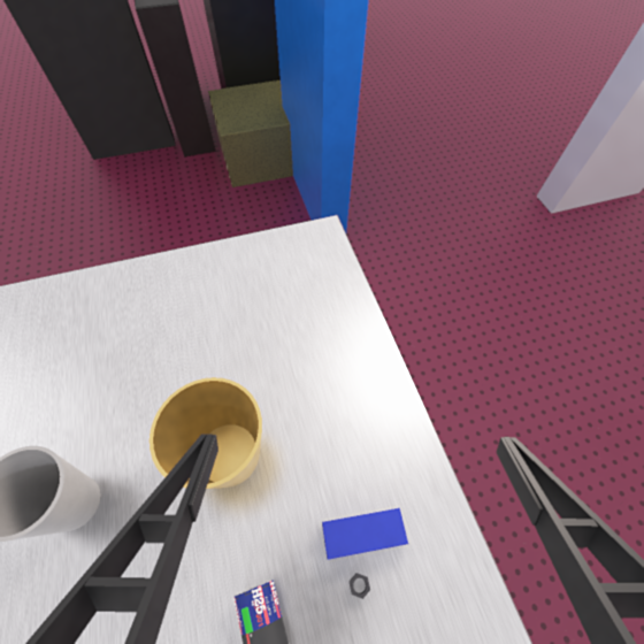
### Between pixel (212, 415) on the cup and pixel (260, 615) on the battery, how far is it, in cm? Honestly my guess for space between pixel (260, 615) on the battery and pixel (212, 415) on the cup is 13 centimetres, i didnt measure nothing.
Roughly 16.6 centimetres

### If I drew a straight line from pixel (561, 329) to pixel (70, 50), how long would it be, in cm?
Roughly 214 centimetres

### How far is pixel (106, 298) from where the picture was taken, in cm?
Roughly 47.9 centimetres

